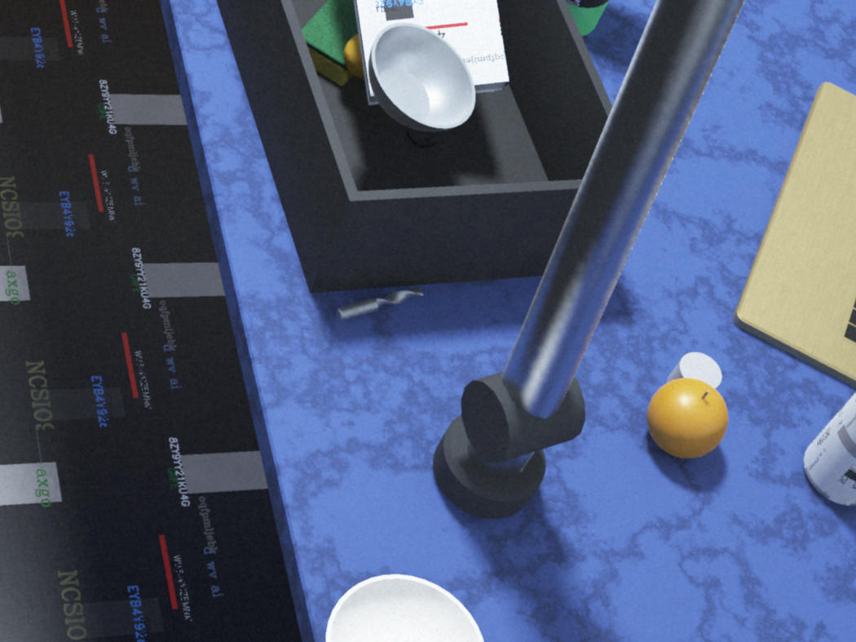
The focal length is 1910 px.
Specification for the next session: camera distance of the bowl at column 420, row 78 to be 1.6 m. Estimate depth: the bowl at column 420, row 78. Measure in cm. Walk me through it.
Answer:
Actual span ~ 9.8 cm
Edges: (376, 37), (462, 122)
Span in pixels = sqrt((462 - 376)**2 + (122 - 37)**2) = 121 px
Depth = focal length * actual span / span in pixels = 1910 * 9.8 / 121 = 154.7 cm
